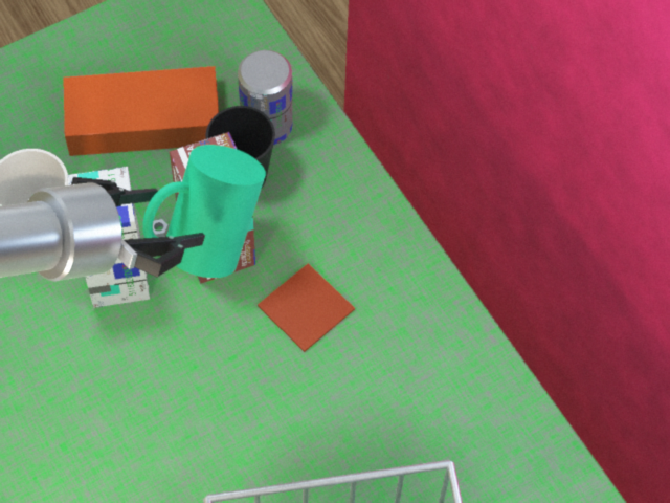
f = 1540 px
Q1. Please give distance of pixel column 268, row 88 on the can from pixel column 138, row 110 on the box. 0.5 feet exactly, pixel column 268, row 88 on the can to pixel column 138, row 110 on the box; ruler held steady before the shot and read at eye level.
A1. I'll go with the given 0.5 feet.

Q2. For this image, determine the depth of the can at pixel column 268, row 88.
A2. 5.1 feet from the camera.

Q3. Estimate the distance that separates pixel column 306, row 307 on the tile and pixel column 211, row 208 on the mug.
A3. Straight line: 1.1 feet.

